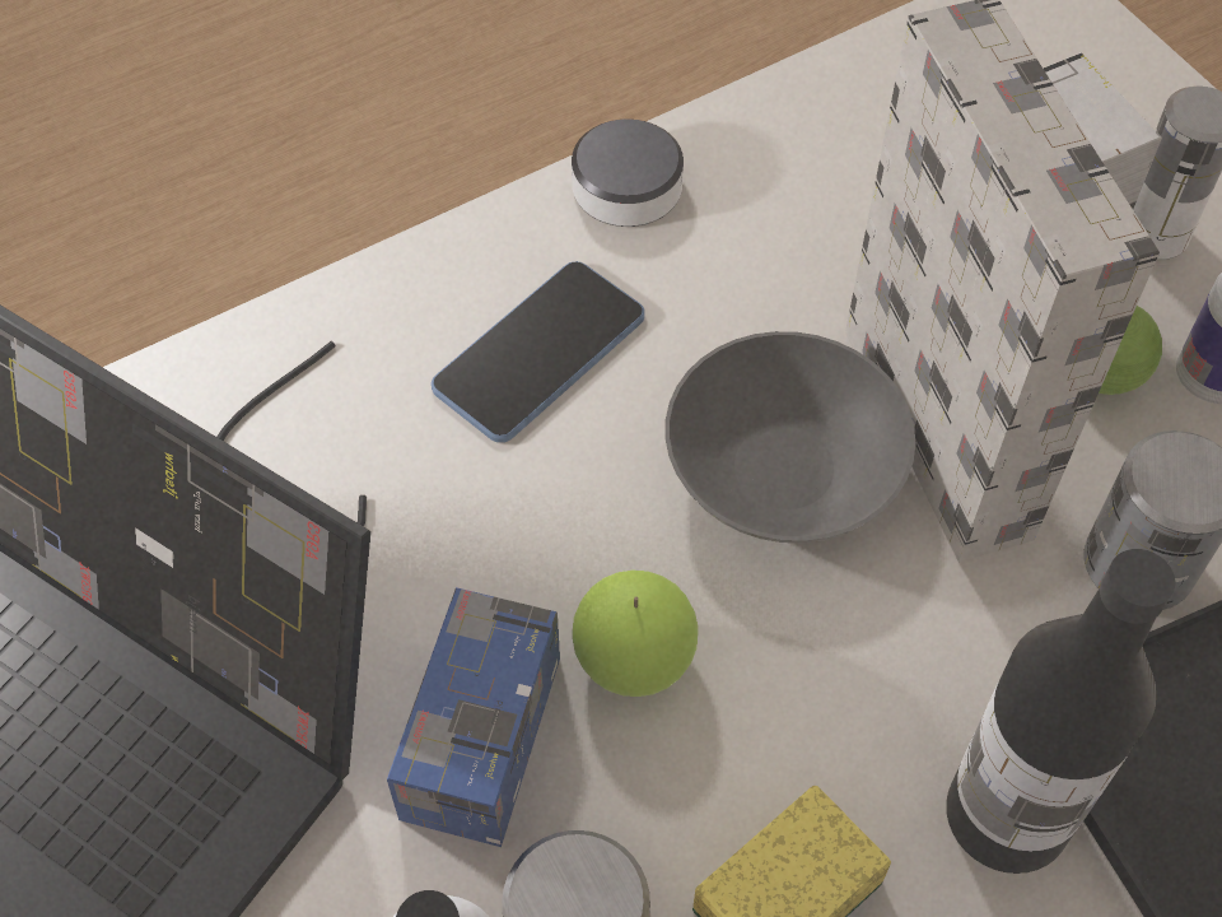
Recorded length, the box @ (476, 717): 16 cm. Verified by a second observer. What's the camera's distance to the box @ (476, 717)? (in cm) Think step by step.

Physical size ≈ 16.0 cm (as stated)
Edge pixels: (438, 830), (510, 601)
Size in pixels = √((510 − 438)² + (830 − 601)²) = 240 px
Focal length ≈ 1660 px
Depth = focal length × physical size / size in pixels = 1660 × 16.0 / 240 = 110.7 cm
